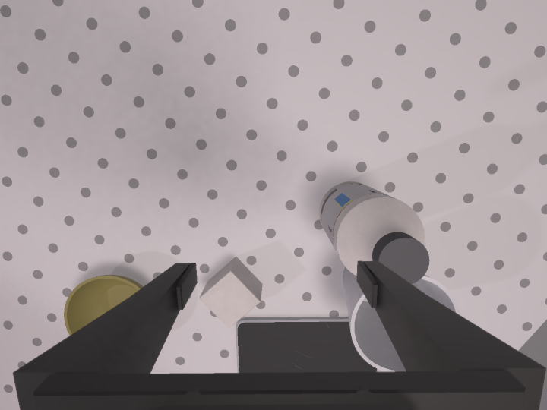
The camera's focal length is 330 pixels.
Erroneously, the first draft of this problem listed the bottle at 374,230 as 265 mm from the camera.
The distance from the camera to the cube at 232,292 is 312 mm.
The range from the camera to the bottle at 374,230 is 214 mm.
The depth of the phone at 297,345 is 358 mm.
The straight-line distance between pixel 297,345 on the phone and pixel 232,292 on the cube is 107 mm.
